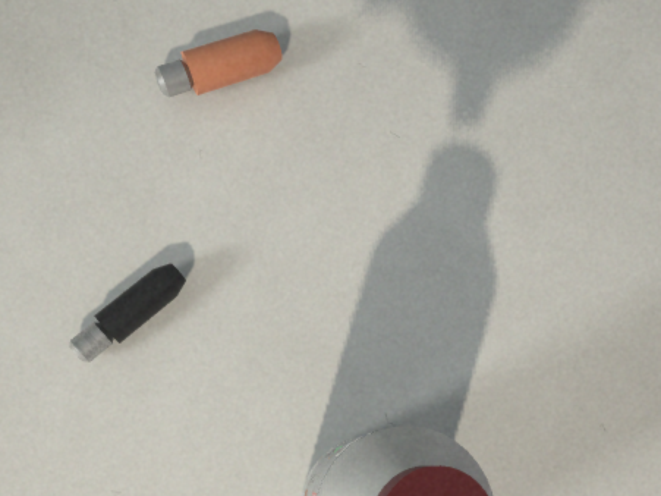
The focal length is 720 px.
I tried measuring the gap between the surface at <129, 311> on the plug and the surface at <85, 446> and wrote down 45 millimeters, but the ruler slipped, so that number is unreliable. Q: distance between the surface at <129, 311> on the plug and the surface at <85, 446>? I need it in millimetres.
54 millimeters.
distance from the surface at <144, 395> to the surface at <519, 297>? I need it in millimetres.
163 millimeters.
